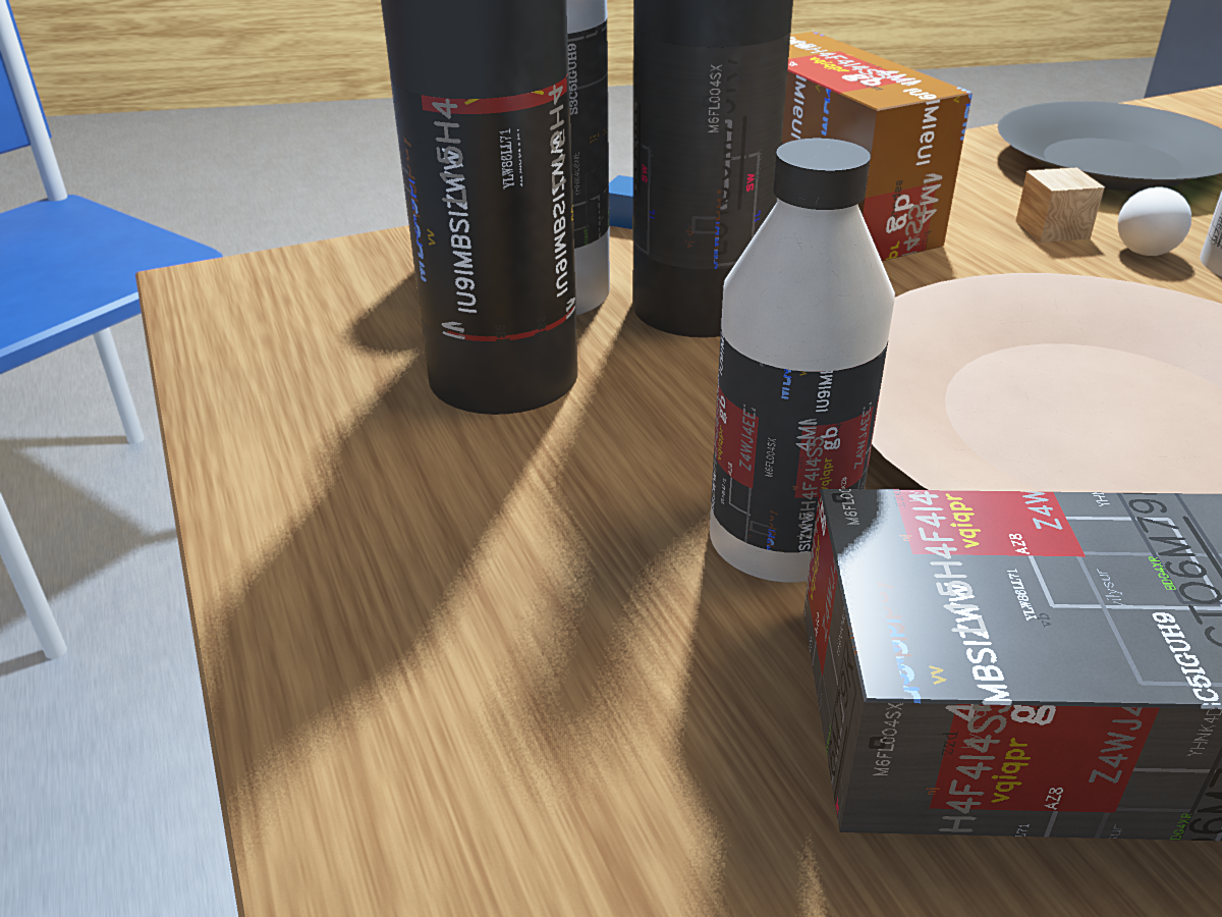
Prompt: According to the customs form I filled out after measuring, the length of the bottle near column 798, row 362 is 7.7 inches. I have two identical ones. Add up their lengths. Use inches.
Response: 15.4 inches.

